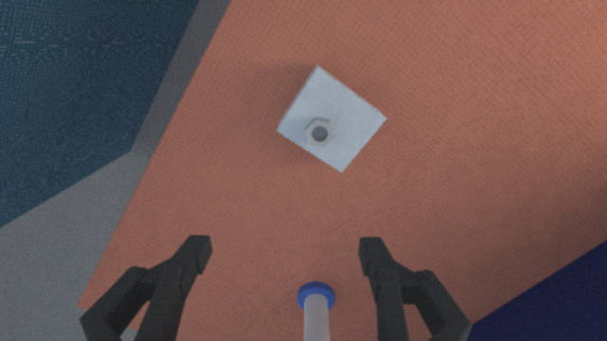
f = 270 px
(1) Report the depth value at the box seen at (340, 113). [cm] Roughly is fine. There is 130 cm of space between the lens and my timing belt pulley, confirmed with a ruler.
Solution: 40 cm
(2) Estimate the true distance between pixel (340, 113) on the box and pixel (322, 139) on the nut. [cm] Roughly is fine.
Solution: 5 cm
